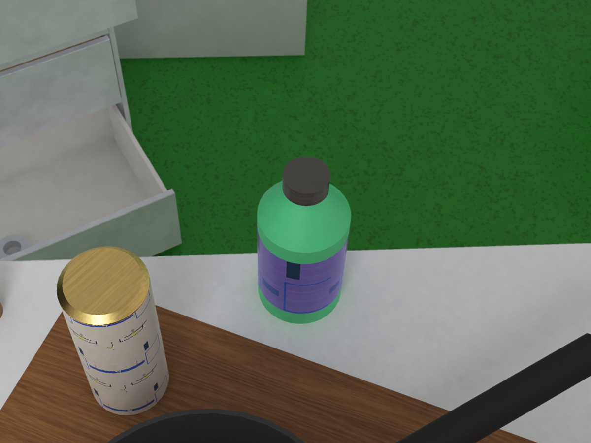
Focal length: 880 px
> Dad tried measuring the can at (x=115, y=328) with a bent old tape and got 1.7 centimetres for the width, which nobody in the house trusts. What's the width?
Somewhere near 5.1 centimetres.
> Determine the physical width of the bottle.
6.1 centimetres or so.
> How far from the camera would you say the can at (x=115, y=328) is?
49.8 centimetres or so.
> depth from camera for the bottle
Roughly 56.5 centimetres from the viewpoint.
